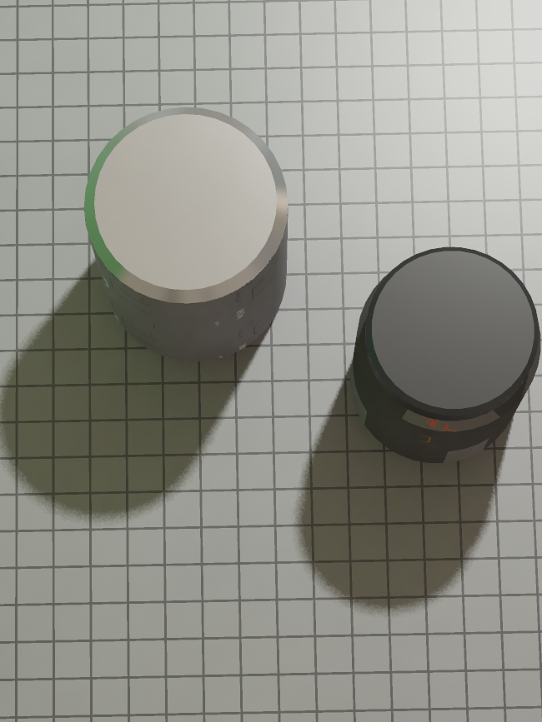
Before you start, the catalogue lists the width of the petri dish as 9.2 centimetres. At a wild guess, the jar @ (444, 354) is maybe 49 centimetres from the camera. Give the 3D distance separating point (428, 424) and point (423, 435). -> 1.5 centimetres
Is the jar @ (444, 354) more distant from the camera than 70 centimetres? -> yes
